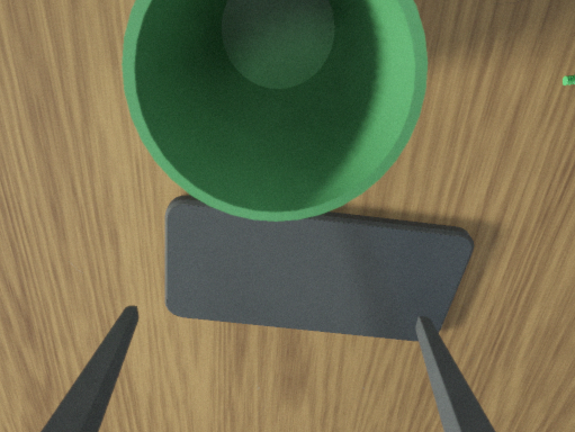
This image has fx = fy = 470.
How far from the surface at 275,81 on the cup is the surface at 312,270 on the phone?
Just about 10 cm.

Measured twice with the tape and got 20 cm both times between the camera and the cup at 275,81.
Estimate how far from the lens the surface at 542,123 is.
That's 21.4 cm.

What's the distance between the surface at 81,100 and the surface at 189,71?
I get 8 cm.

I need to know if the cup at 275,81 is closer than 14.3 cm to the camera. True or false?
False

